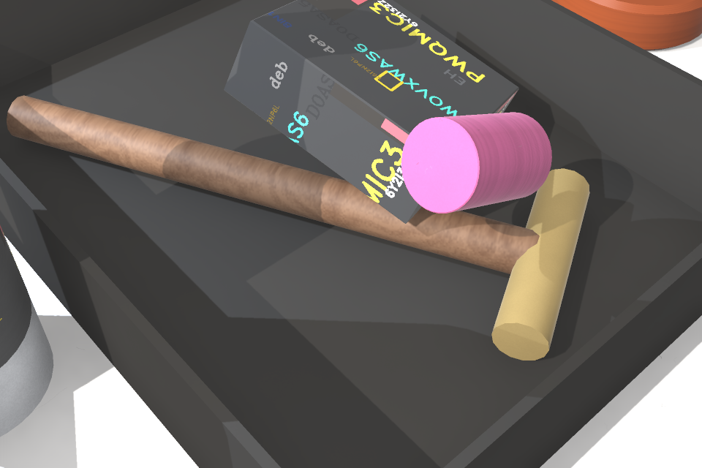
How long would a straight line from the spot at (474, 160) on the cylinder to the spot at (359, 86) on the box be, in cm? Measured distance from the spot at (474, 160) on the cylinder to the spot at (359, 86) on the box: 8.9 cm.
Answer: 8.9 cm
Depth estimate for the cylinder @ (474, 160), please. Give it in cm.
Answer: 34.8 cm
